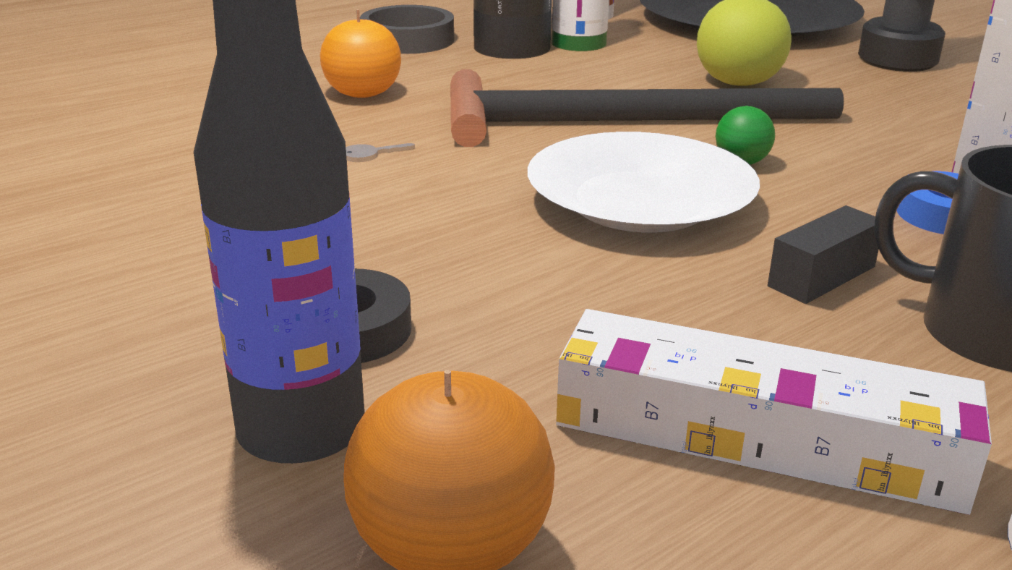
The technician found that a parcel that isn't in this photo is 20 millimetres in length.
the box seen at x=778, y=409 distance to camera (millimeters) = 433
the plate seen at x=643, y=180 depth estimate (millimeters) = 718
